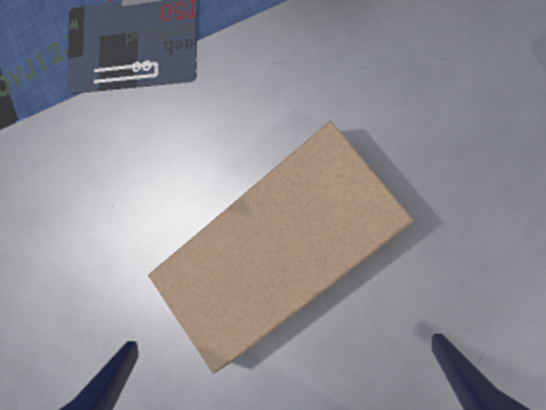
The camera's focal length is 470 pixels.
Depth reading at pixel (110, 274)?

11 inches

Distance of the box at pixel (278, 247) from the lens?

8.9 inches

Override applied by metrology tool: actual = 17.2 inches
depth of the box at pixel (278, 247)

17.2 inches

